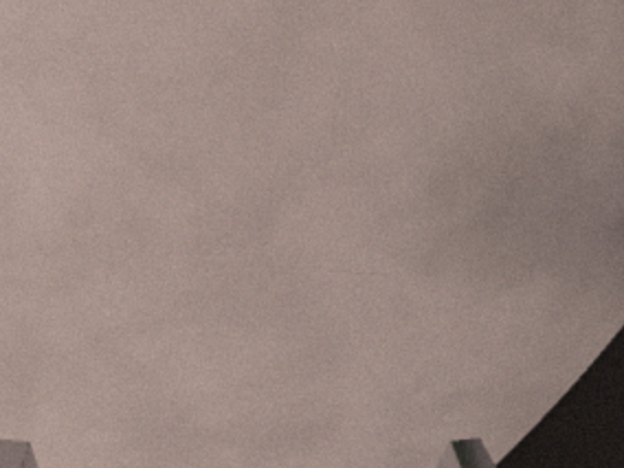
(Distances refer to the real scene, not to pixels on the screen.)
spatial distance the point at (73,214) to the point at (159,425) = 0.129 m
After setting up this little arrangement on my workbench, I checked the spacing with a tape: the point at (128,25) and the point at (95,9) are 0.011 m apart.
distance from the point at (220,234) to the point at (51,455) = 0.175 m
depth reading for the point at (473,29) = 0.176 m
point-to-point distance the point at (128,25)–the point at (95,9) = 0.011 m
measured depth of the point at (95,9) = 0.147 m
